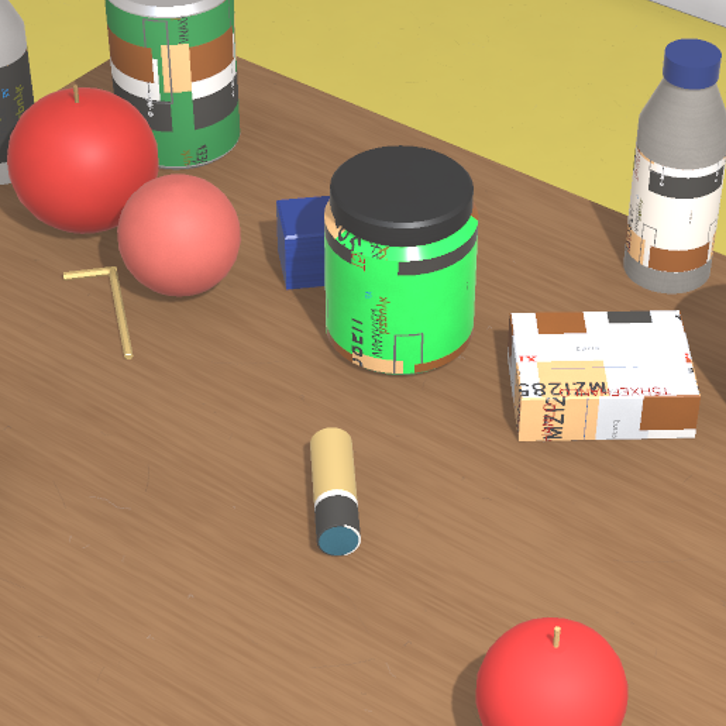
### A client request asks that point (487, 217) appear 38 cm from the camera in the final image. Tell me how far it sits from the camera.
116.5 cm

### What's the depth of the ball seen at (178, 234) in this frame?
106 cm

